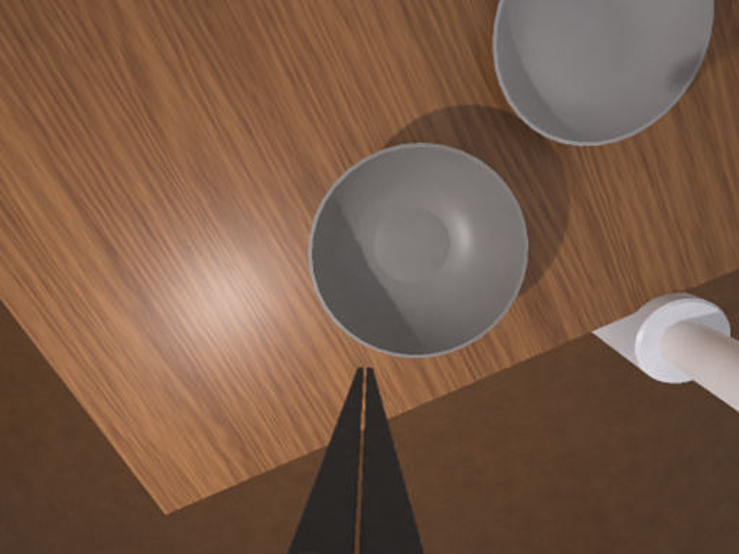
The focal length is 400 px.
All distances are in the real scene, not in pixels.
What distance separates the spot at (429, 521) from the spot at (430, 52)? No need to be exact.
approx 135 cm

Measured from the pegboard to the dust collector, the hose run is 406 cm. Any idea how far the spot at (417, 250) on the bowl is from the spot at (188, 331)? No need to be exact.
~26 cm

